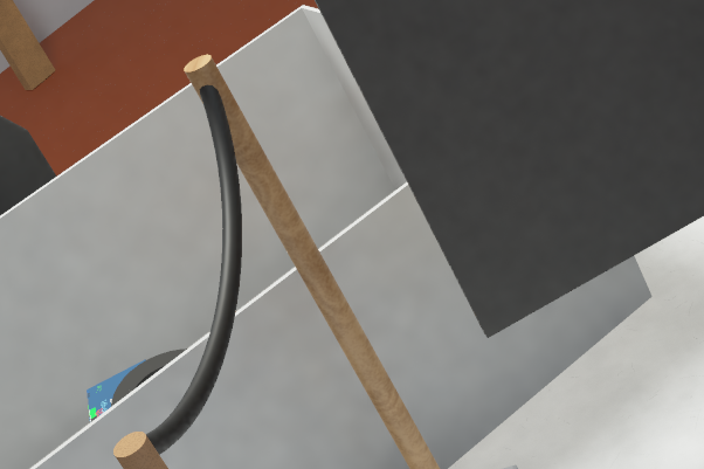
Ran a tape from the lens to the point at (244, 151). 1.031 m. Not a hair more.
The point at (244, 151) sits 1.031 m from the camera.
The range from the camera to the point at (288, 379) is 1.186 m.
